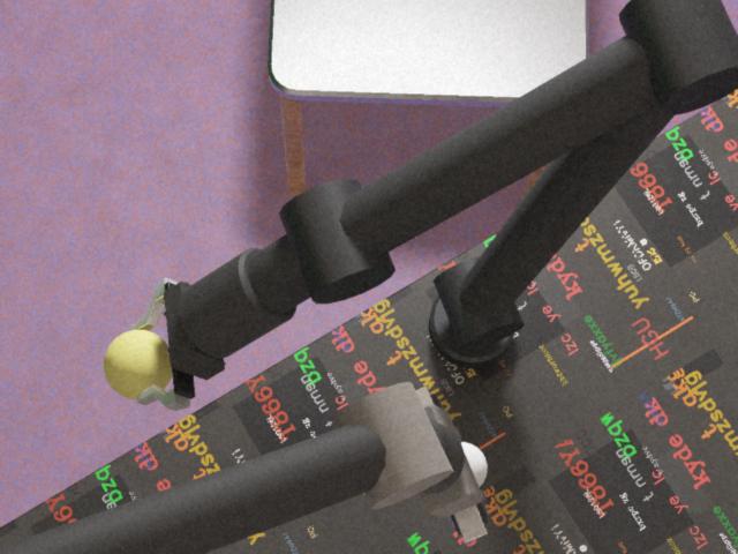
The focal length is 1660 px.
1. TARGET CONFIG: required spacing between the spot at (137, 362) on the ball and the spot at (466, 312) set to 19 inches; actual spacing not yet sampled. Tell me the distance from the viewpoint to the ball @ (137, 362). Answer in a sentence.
It's roughly 52 inches from the lens.
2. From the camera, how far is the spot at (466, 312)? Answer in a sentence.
Its depth is about 61.5 inches.
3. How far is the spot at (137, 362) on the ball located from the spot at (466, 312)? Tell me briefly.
Straight line: 14.5 inches.
